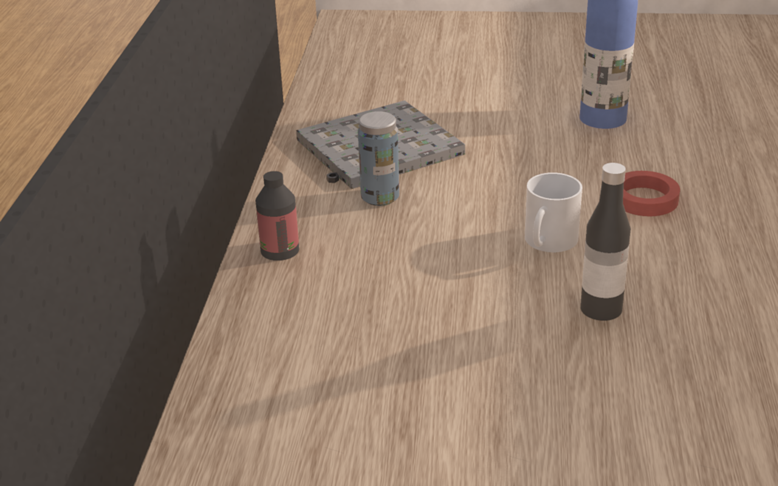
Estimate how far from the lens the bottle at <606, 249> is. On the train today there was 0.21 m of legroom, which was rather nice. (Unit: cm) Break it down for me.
Physical size: about 5.9 cm
Edges: (585, 239), (629, 243)
Size in pixels = sqrt((629 - 585)^2 + (243 - 239)^2) = 44 px
Focal length: about 1150 px
Depth = focal length * physical size / size in pixels = 1150 * 5.9 / 44 = 154.2 cm
